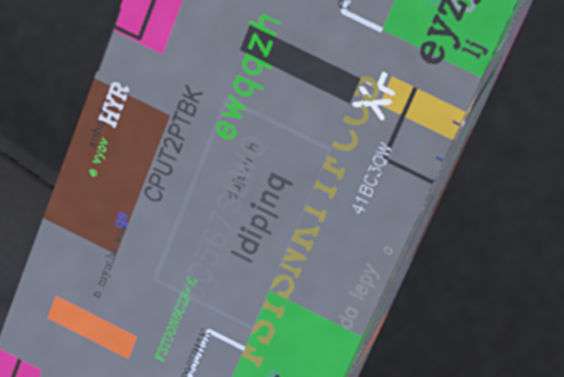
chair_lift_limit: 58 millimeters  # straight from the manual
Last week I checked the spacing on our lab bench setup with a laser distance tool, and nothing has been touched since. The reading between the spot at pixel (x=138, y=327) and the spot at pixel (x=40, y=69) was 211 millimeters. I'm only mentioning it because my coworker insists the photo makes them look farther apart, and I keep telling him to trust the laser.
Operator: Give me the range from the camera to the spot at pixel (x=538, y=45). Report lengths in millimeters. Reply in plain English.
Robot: Relative to the camera, the spot at pixel (x=538, y=45) sits at a depth of 489 millimeters.
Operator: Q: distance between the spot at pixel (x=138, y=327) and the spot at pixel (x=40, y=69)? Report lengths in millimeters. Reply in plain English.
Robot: The spot at pixel (x=138, y=327) and the spot at pixel (x=40, y=69) are 211 millimeters apart.
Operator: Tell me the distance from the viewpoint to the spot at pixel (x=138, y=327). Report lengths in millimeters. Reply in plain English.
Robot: Seen from the camera, the spot at pixel (x=138, y=327) lies at a depth of 398 millimeters.
